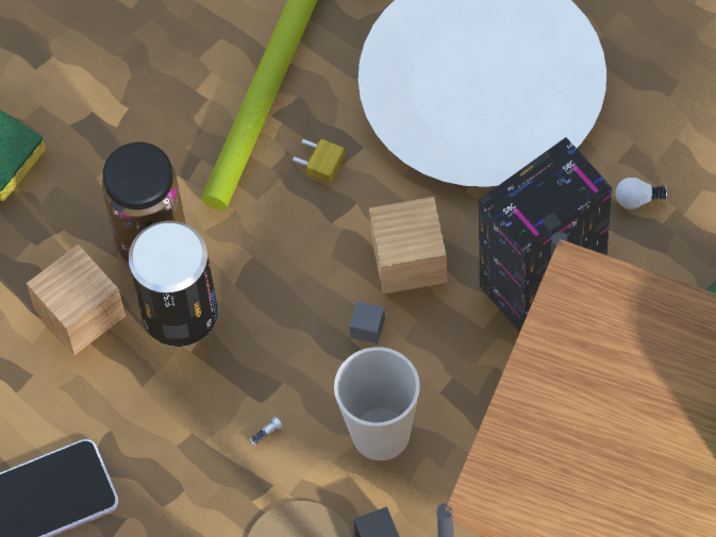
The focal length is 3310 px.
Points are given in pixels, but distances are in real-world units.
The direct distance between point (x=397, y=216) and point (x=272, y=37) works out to 0.2 m.
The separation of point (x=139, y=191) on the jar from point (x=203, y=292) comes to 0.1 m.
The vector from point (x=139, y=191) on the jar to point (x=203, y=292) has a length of 0.1 m.
